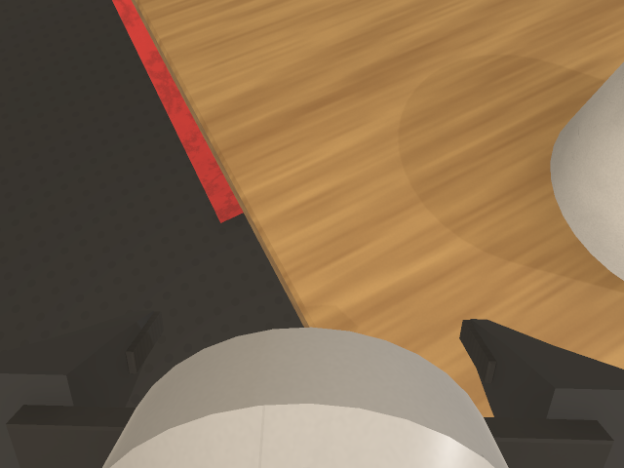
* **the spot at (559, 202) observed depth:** 17.3 cm
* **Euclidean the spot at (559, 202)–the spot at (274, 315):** 83.3 cm
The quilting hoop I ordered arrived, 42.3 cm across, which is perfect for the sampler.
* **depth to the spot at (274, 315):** 95.3 cm
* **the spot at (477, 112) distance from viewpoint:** 19.4 cm
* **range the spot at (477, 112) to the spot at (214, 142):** 13.1 cm
